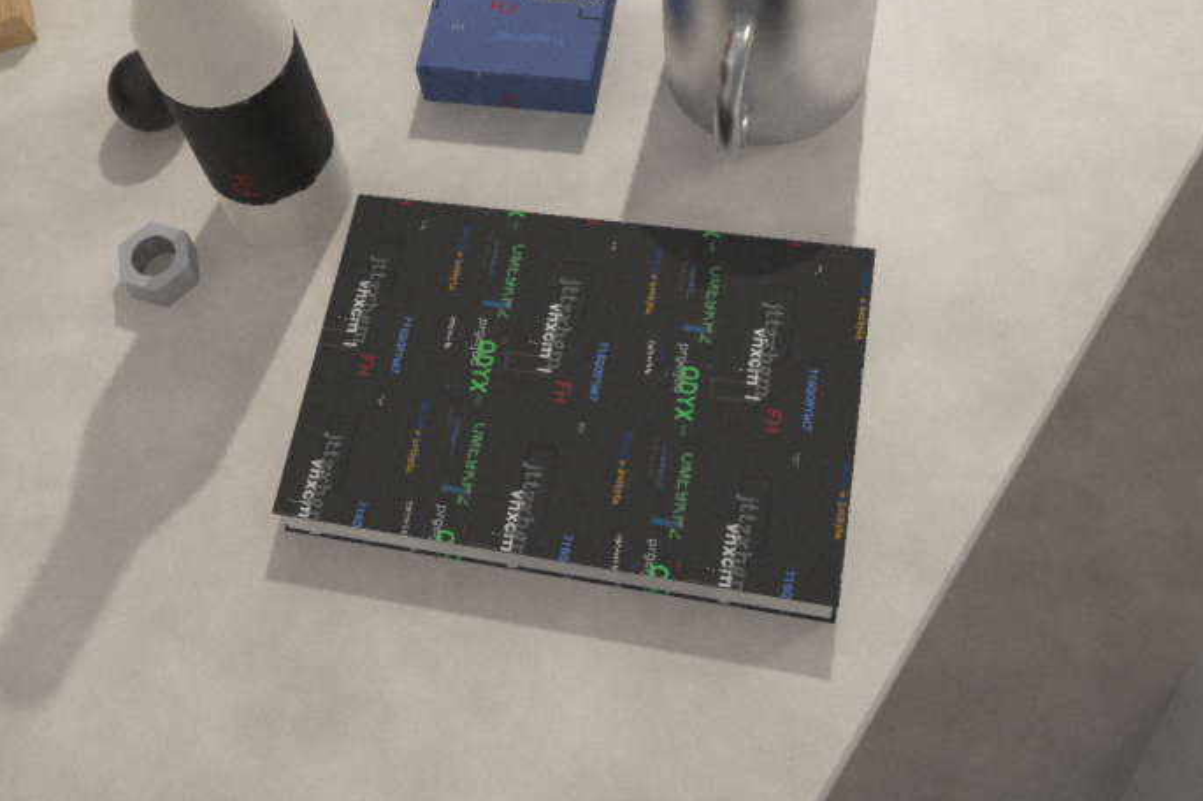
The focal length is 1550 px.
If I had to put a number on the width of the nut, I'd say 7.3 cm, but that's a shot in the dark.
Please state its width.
about 3.5 cm
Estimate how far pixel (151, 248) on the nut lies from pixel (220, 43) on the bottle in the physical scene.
about 15.8 cm
